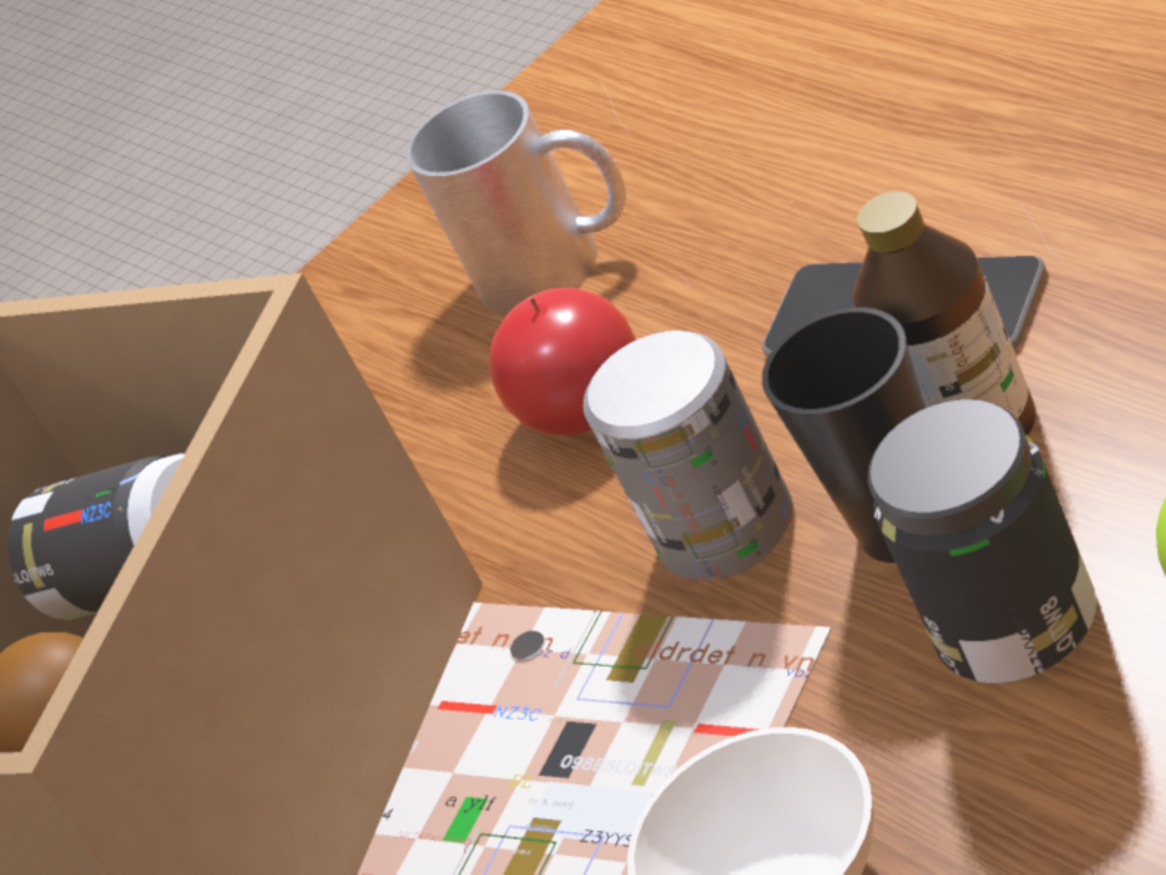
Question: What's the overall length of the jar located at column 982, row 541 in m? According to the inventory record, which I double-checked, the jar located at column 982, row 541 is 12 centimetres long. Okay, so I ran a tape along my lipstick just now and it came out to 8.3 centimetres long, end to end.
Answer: 0.12 m

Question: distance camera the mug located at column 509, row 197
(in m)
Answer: 1.54 m

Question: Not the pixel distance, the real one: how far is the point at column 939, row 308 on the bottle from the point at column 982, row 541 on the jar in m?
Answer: 0.14 m

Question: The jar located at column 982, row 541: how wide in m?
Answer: 0.07 m

